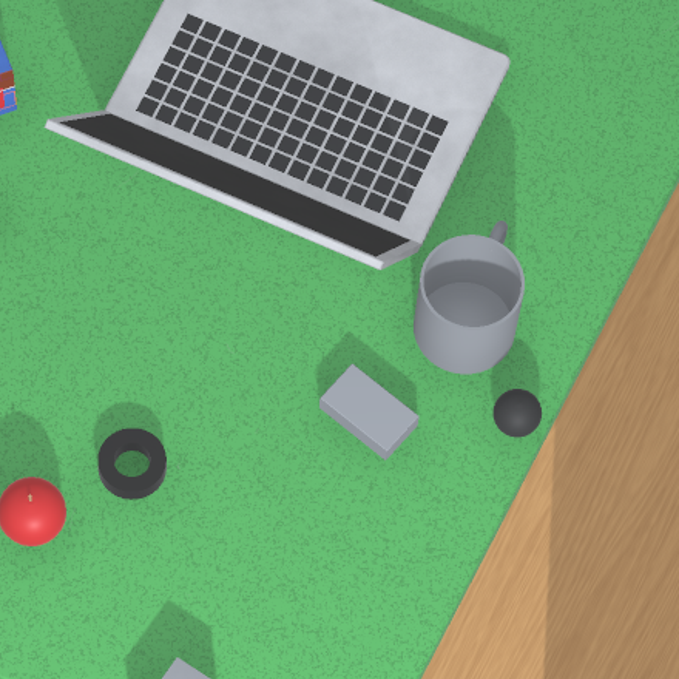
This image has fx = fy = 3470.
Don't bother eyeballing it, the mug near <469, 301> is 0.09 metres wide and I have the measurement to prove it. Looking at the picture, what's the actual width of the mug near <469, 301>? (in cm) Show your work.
Real size = 9.0 cm (given)
There's nothing to calculate: the width is 9.0 cm.
